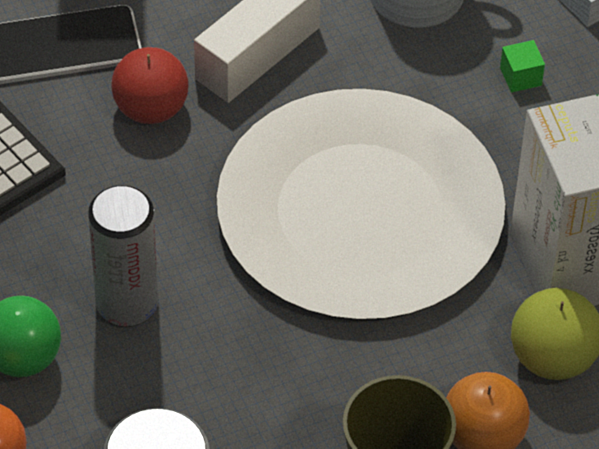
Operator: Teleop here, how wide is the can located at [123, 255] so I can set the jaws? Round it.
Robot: Probably around 5 centimetres.
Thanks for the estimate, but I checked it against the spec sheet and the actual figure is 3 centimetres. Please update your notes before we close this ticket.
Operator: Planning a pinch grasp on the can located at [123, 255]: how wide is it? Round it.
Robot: From what you told me, 3 centimetres.
